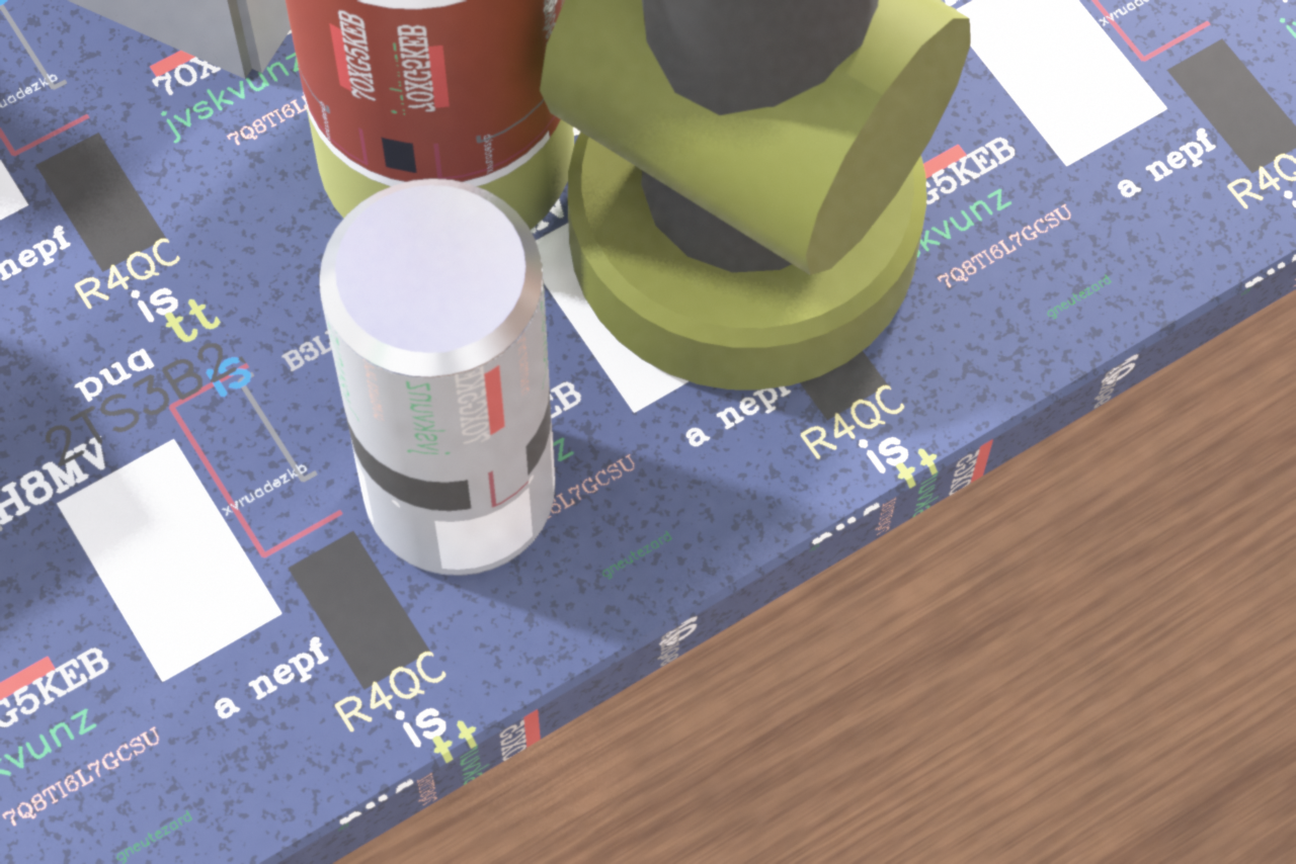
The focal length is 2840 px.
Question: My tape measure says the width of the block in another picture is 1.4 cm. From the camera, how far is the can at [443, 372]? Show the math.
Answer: Real size ~ 5.1 cm
Edges: (340, 387), (548, 367)
Size in the image = sqrt((548 - 340)**2 + (387 - 367)**2) = 209 px
Depth = focal length * real size / size in the image = 2840 * 5.1 / 209 = 69.3 cm
